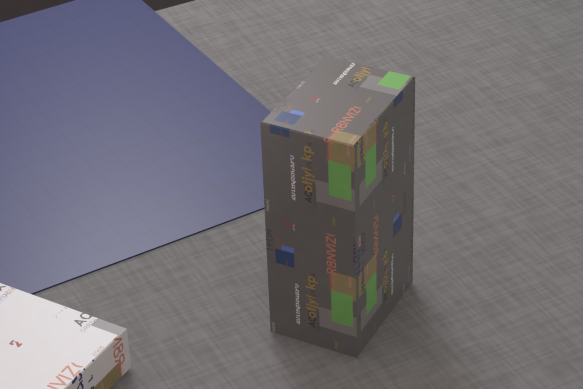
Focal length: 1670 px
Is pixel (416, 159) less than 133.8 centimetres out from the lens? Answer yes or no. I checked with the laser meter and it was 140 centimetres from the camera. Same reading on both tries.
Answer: no
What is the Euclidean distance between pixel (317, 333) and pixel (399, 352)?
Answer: 6 centimetres
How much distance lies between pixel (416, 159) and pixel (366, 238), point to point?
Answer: 26.3 centimetres
